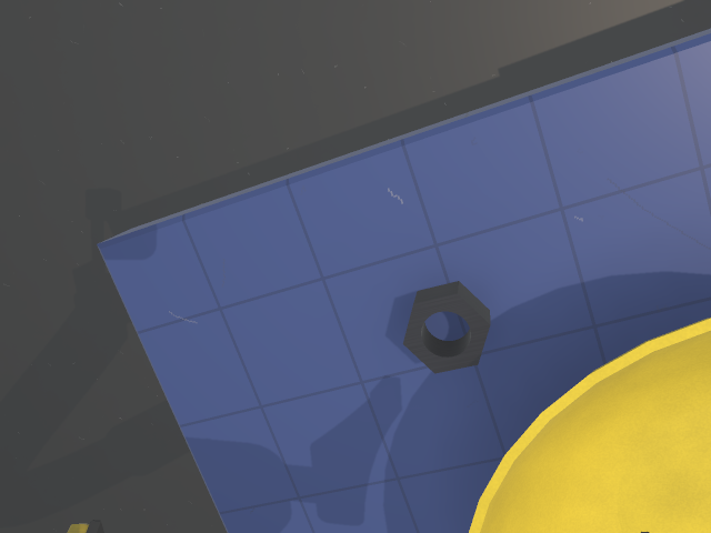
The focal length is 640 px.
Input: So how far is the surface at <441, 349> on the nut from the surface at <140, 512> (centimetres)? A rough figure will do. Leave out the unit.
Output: 138
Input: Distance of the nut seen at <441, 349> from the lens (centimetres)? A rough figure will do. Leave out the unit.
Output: 22
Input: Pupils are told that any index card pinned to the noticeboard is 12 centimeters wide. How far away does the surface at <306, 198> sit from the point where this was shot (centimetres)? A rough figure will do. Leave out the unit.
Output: 22
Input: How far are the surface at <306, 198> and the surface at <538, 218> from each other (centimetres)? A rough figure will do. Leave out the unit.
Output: 8
